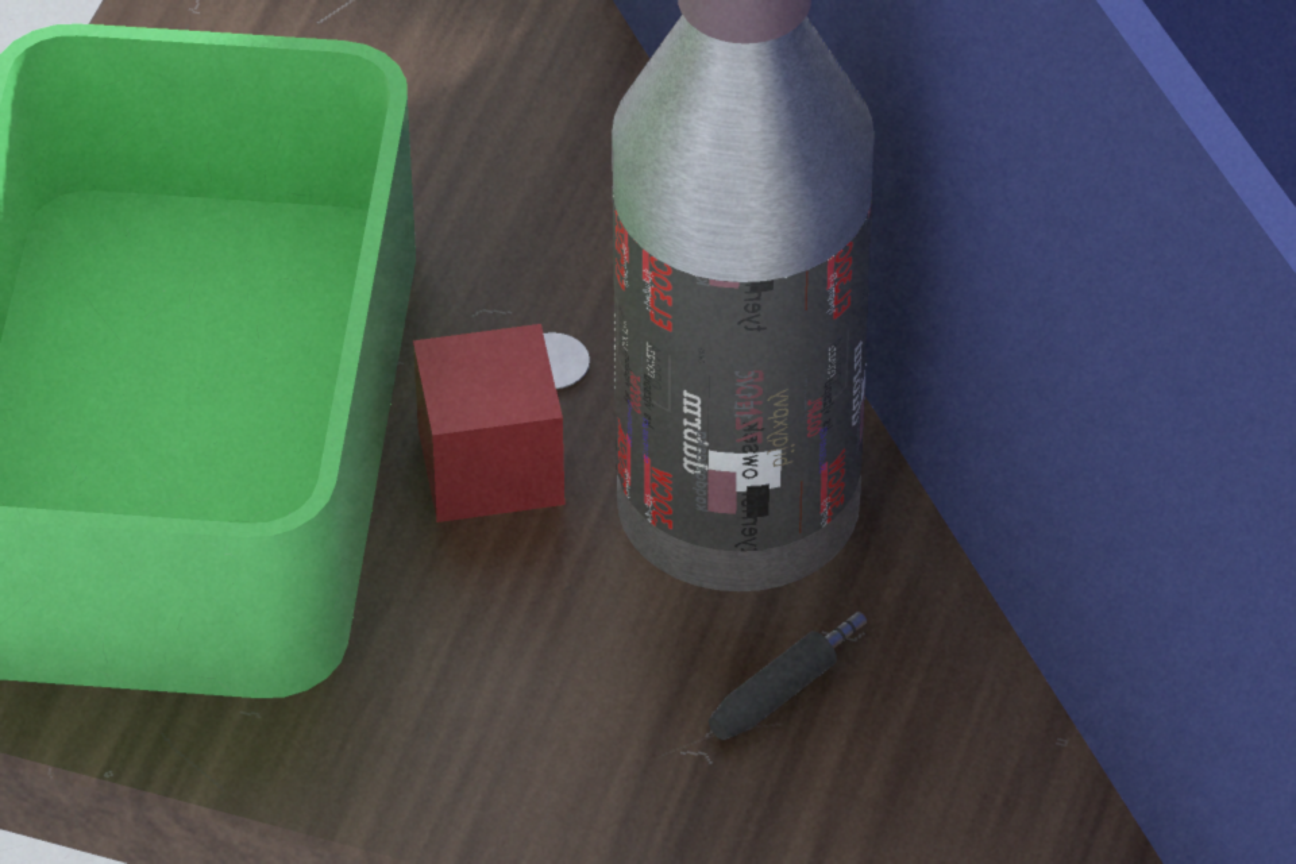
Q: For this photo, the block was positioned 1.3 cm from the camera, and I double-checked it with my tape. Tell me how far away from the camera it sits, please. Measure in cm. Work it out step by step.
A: 1.3 cm can't be right, so I'll go by the picture.
True size ≈ 3.7 cm
Opposite edges: (418, 432), (560, 413)
Size in pixels = √((560 - 418)² + (432 - 413)²) = 143 px
Focal length ≈ 5190 px
Distance from the camera = focal length · true size / size in pixels = 5190 · 3.7 / 143 = 134.3 cm
